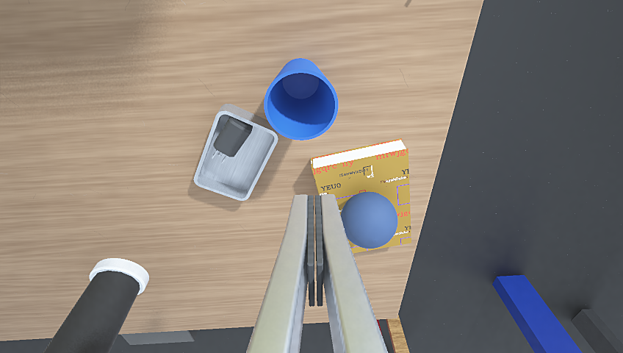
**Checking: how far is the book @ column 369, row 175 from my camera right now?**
37 cm

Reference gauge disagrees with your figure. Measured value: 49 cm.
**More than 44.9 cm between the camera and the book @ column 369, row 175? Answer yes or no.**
yes

